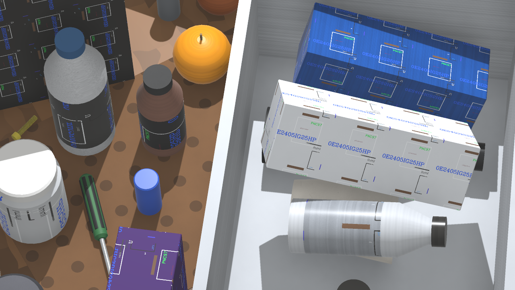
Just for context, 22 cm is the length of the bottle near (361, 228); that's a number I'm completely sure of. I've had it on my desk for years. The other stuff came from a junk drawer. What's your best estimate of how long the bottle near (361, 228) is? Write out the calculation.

Actual span ~ 22.0 cm, as given
No estimate is needed, so the answer is 22.0 cm.
